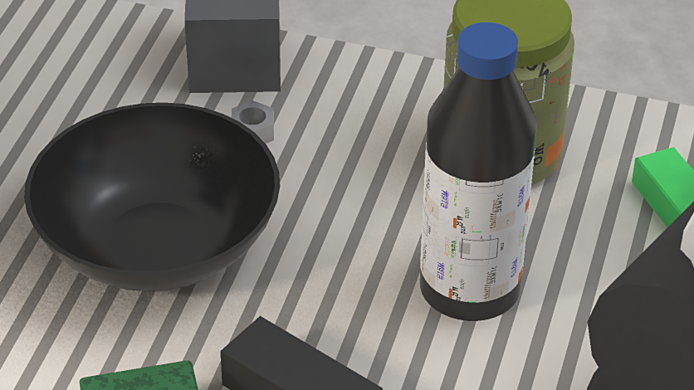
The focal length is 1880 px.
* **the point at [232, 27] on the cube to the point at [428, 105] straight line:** 13 cm
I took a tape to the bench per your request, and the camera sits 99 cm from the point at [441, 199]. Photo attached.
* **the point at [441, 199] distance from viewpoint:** 99 cm
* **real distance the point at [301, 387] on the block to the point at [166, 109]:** 22 cm
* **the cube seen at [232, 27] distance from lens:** 115 cm
